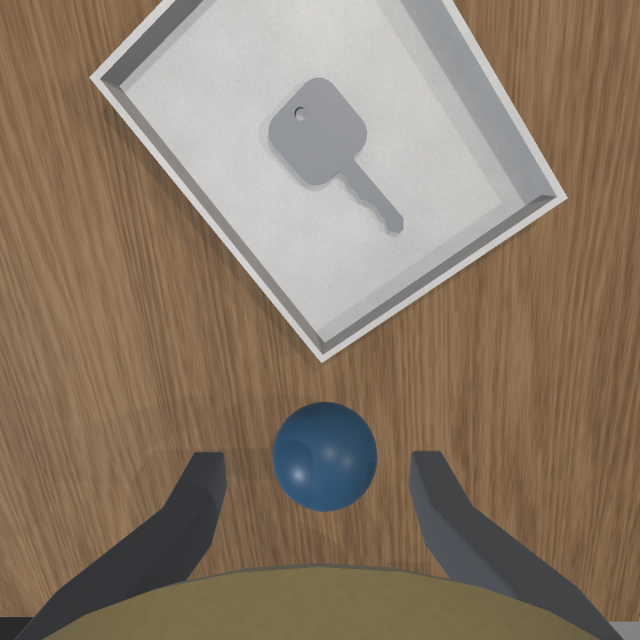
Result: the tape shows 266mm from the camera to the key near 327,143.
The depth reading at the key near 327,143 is 266mm.
